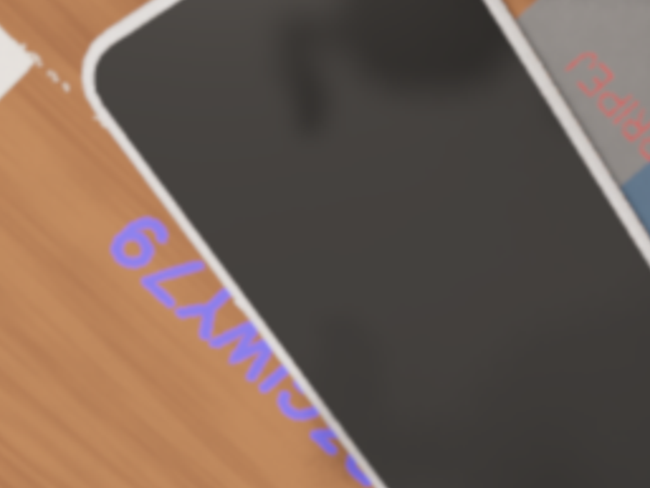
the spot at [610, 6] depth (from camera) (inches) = 8.5
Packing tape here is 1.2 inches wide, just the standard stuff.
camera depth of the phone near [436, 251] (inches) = 8.9
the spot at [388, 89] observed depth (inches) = 8.5
